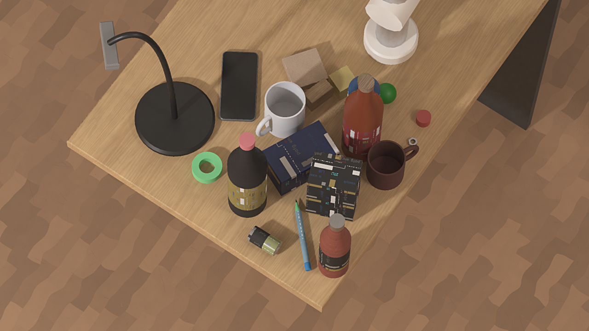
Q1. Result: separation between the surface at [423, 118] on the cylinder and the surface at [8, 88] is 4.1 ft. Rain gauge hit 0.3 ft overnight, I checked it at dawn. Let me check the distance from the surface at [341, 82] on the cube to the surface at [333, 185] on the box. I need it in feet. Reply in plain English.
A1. Straight-line distance, the surface at [341, 82] on the cube to the surface at [333, 185] on the box: 1 ft.

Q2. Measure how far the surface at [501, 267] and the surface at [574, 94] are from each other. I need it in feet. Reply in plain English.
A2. The segment joining the surface at [501, 267] and the surface at [574, 94] has a length of 1.5 ft.

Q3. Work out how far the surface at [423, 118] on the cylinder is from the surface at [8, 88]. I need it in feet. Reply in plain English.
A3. The direct distance between the surface at [423, 118] on the cylinder and the surface at [8, 88] works out to 4.1 ft.

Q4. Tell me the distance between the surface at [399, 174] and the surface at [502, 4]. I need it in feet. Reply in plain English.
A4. A string stretched from the surface at [399, 174] to the surface at [502, 4] would measure 1.5 ft.

